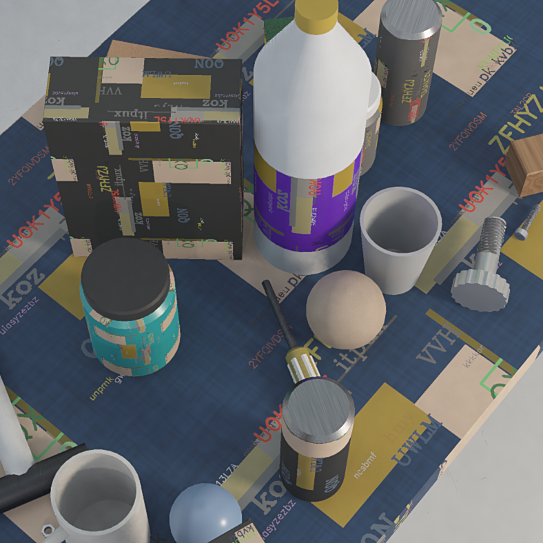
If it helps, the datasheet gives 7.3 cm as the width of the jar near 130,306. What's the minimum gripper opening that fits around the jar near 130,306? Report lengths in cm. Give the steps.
Real size = 7.3 cm (as stated)
No estimate is needed, so the answer is 7.3 cm.
